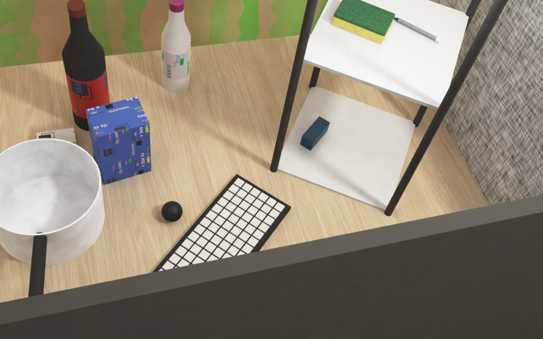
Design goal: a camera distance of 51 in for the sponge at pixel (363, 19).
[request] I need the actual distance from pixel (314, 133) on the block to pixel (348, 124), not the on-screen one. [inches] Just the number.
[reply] 4.1
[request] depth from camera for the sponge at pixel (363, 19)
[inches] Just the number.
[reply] 43.3
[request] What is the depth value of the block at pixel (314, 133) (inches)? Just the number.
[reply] 52.8
